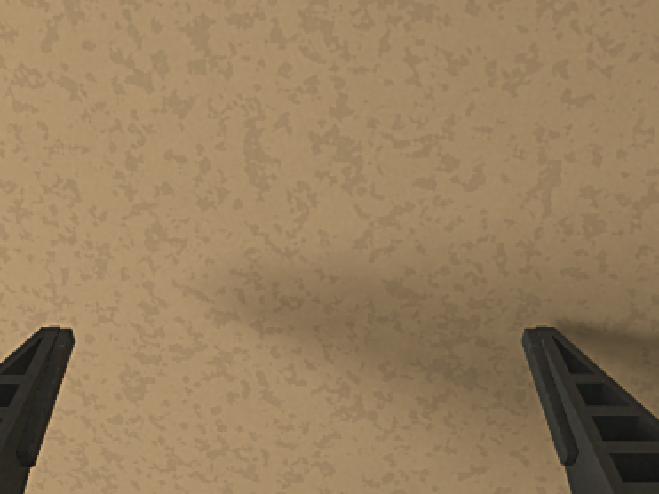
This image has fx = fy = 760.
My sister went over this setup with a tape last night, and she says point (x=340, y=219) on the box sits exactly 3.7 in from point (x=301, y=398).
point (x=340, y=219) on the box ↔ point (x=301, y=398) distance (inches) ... 3.7
